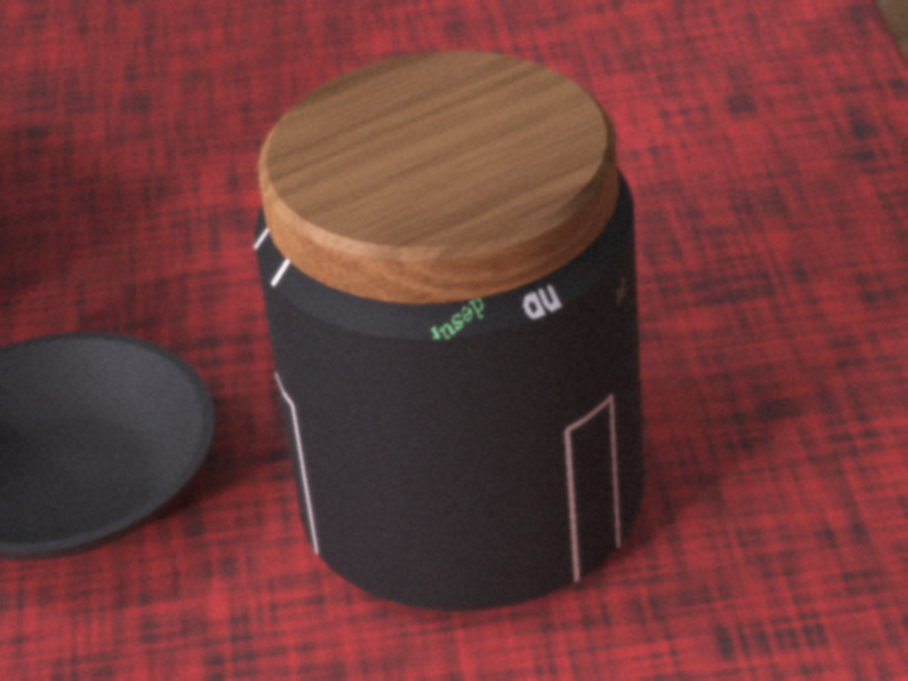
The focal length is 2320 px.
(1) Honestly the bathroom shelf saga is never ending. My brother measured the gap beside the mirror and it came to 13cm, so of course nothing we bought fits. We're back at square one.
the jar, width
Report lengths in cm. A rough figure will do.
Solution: Just about 8cm.
